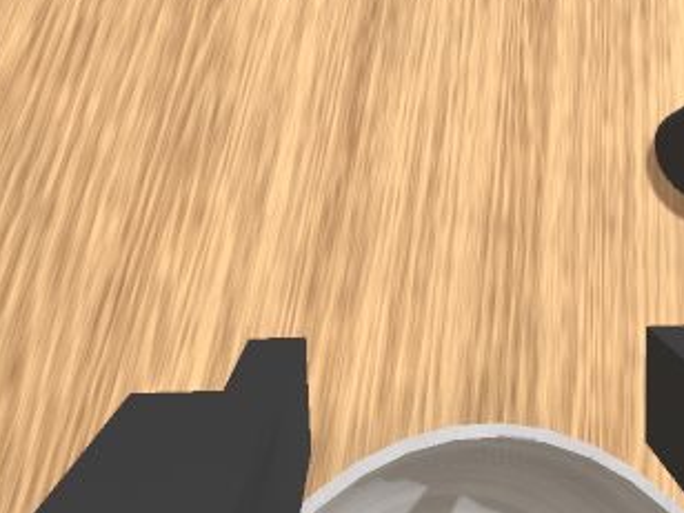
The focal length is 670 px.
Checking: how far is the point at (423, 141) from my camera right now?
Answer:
approximately 0.224 m
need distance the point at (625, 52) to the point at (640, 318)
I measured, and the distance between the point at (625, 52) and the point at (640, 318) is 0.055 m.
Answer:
0.055 m
